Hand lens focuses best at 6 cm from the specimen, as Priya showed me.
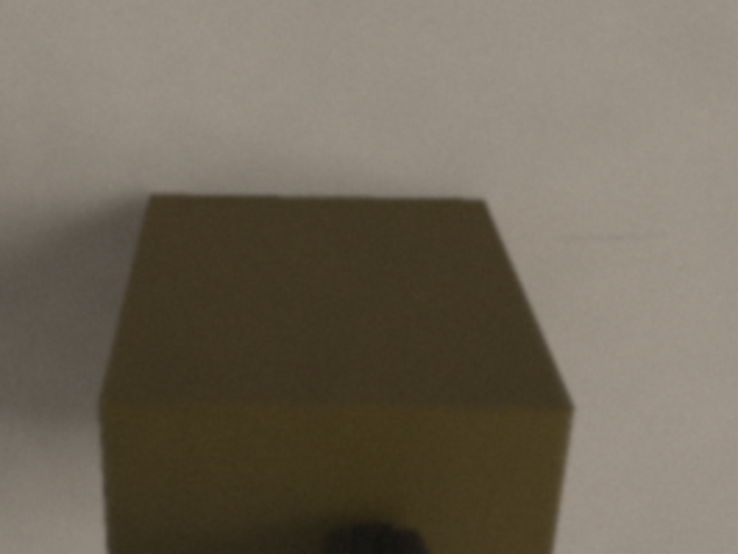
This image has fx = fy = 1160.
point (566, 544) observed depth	18 cm.
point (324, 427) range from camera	10 cm.
